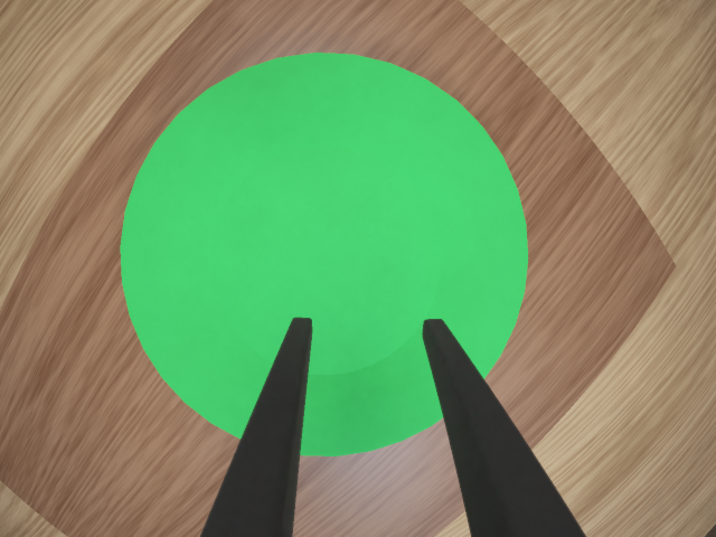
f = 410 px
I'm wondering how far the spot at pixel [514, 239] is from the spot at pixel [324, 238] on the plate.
0.11 metres
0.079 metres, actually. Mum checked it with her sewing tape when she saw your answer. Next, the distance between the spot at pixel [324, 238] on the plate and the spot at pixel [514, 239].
0.079 metres
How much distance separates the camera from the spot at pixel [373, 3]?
0.155 metres
